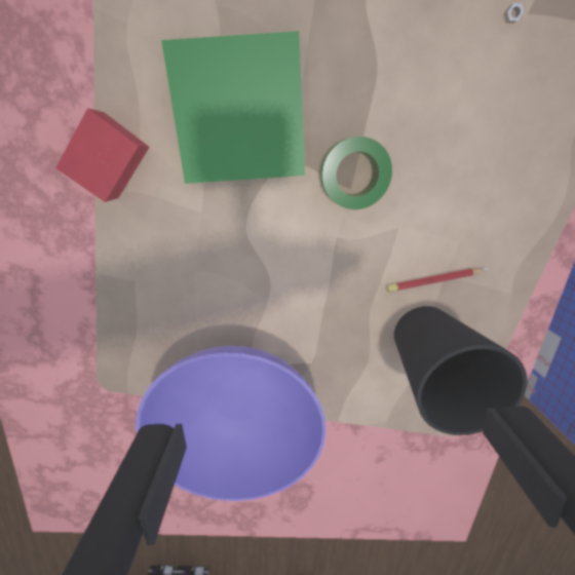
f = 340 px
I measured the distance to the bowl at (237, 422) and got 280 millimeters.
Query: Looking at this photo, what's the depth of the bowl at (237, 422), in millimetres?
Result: 280
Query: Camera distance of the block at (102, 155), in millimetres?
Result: 191
